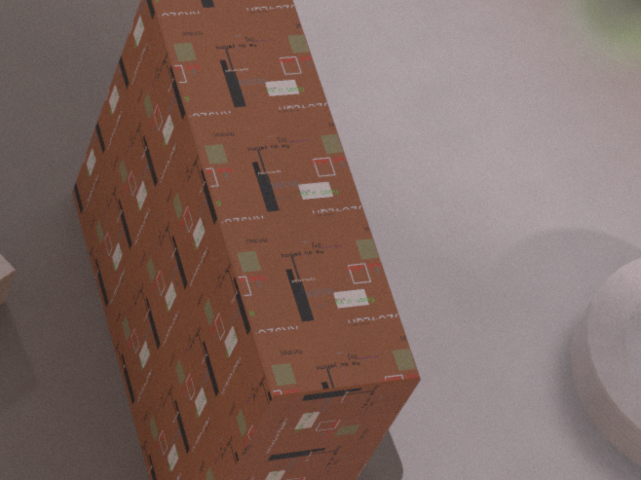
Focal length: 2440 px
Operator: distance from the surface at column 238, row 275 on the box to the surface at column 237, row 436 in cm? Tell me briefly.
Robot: I'd say 6.6 centimetres.
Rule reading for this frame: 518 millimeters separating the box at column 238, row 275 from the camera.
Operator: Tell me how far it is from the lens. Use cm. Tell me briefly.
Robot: From what you told me, 51.8 centimetres.
